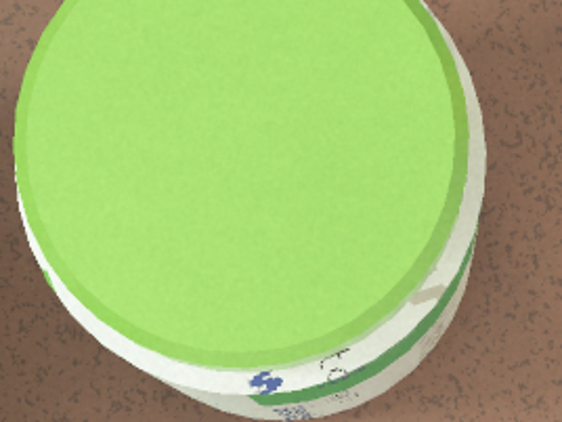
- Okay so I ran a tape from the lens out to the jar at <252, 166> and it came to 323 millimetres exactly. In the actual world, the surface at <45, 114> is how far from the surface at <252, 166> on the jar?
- 27 millimetres
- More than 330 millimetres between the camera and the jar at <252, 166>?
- no
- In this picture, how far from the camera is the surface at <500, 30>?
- 431 millimetres
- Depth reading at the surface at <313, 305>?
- 320 millimetres
